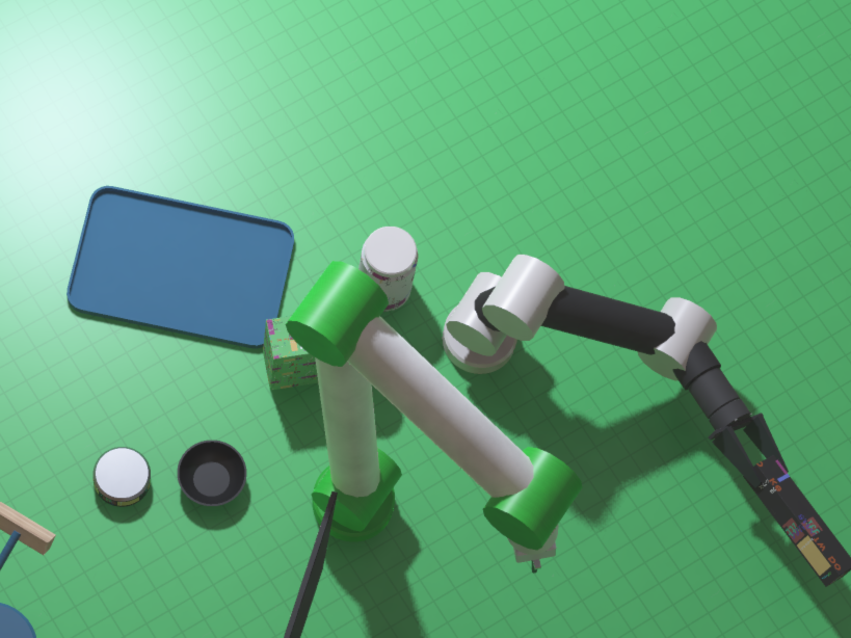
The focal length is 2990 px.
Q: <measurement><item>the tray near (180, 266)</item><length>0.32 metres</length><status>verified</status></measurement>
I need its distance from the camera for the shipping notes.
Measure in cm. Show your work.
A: True span ≈ 32.0 cm (as stated)
Edge pixels: (78, 245), (282, 288)
Span in the image = √((282 - 78)² + (288 - 245)²) = 208 px
Distance = focal length · true span / span in the image = 2990 · 32.0 / 208 = 460.0 cm
